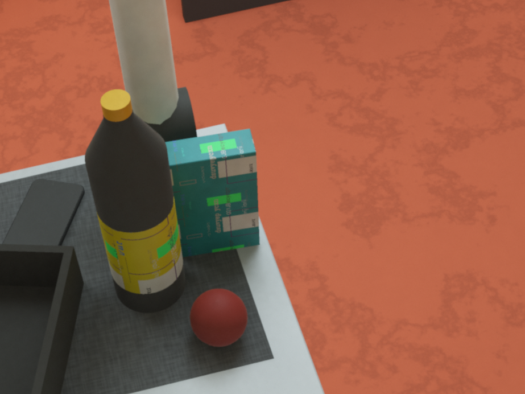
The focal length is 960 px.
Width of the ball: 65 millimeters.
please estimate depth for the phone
1282 millimeters
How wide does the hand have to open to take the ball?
65 millimeters
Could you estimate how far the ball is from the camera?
1084 millimeters
